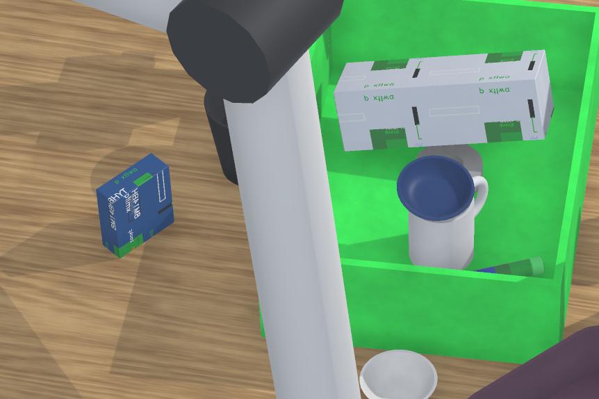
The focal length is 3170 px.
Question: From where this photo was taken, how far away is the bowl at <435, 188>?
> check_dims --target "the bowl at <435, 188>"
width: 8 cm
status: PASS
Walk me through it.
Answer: Actual size = 8.0 cm, as given
Opposite edges: (397, 188), (474, 188)
Size in the image = 474 - 397 = 77 px
Depth = focal length * actual size / size in the image = 3170 * 8.0 / 77 = 329.4 cm
